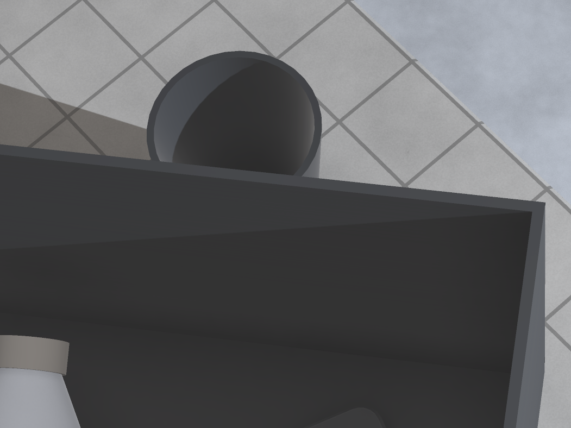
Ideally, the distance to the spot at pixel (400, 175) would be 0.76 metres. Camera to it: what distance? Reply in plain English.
0.954 metres, roughly.
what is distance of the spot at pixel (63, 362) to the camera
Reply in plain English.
0.872 metres.
